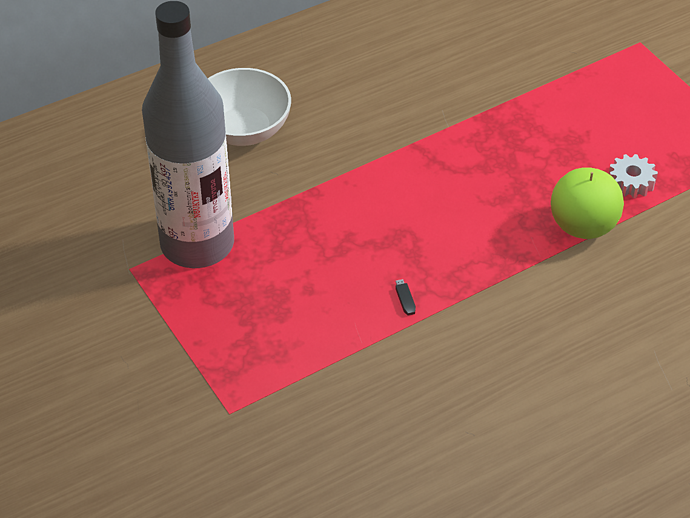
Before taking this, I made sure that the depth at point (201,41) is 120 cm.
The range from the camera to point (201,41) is 120 cm.
